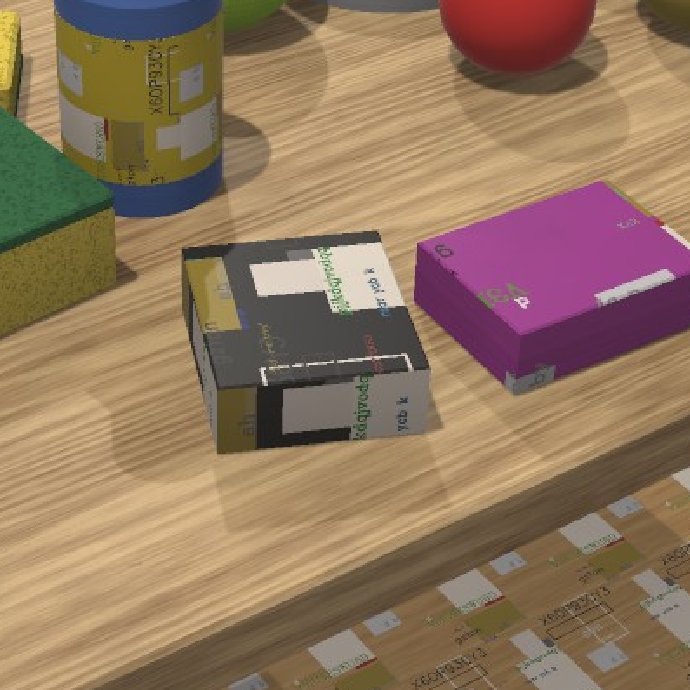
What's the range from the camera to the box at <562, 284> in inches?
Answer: 27.7
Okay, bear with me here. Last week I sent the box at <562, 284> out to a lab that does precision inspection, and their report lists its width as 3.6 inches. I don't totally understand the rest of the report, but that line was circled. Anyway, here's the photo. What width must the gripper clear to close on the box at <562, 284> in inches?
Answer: 3.6
